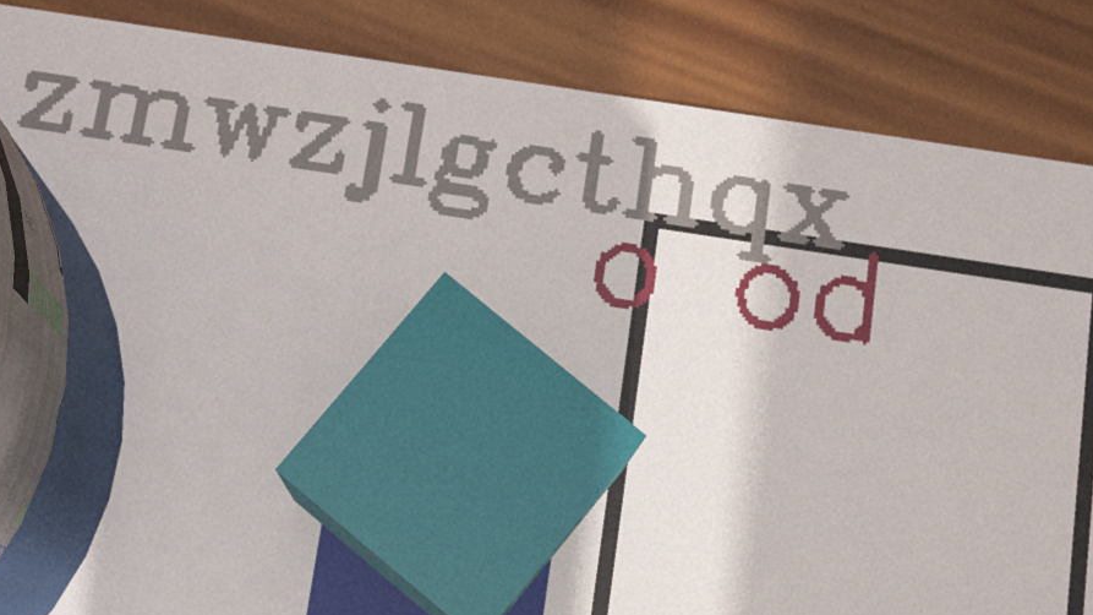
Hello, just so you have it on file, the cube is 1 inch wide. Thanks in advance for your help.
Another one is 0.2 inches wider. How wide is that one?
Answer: 1.2 inches
